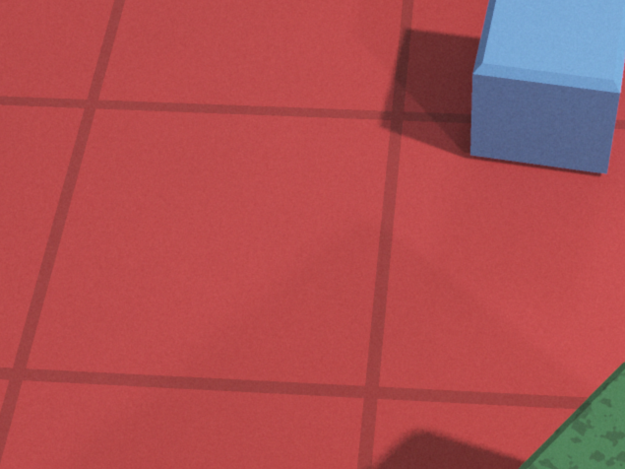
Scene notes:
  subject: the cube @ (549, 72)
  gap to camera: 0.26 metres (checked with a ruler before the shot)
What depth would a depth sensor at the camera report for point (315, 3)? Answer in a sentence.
It's 0.316 metres away.
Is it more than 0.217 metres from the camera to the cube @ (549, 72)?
yes
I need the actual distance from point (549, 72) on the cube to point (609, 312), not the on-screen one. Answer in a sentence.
I get 0.049 metres.
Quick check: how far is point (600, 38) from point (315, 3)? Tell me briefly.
Straight line: 0.079 metres.
